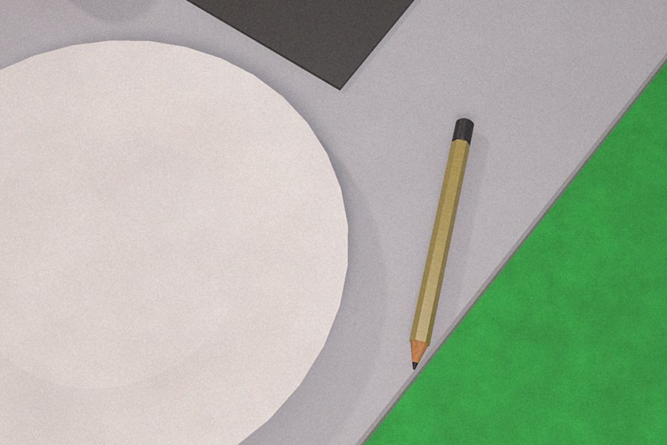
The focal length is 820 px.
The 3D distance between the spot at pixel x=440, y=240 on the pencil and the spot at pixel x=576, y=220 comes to 1091 mm.
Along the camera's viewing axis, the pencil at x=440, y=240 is 435 mm out.
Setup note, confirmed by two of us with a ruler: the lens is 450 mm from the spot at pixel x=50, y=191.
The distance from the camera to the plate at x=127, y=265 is 432 mm.
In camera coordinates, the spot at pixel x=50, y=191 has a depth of 450 mm.
